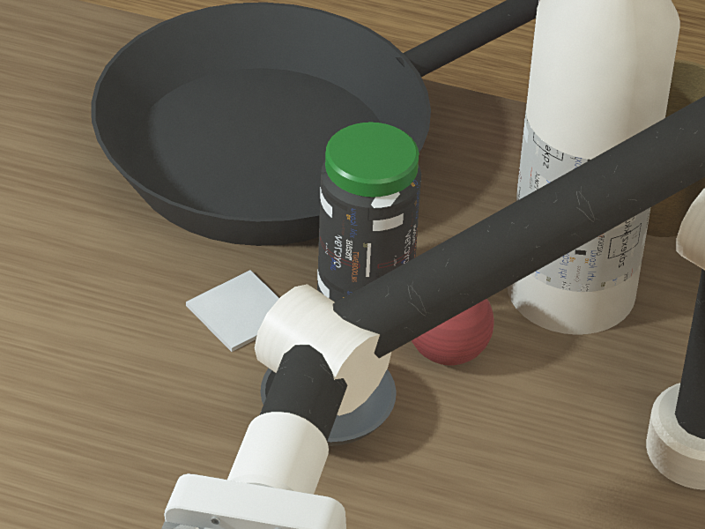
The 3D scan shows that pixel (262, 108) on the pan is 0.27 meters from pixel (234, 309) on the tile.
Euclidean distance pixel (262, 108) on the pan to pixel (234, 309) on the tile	0.27 meters
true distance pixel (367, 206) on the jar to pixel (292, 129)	0.3 meters
